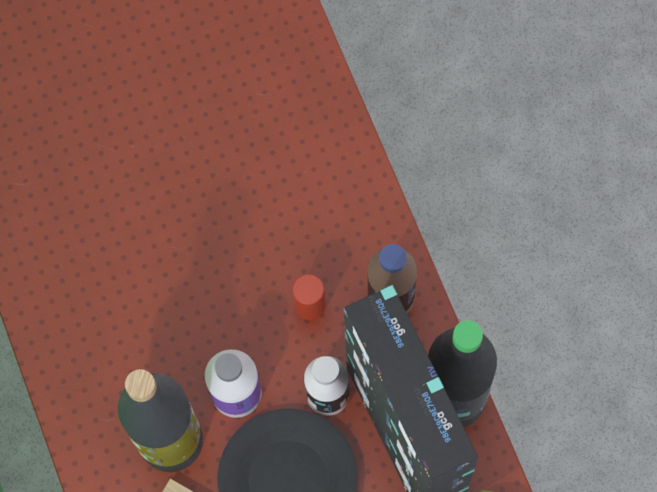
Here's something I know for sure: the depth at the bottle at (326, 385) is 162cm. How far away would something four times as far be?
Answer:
It works out to 648cm.
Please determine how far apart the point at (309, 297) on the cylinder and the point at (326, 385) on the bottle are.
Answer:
I get 10cm.
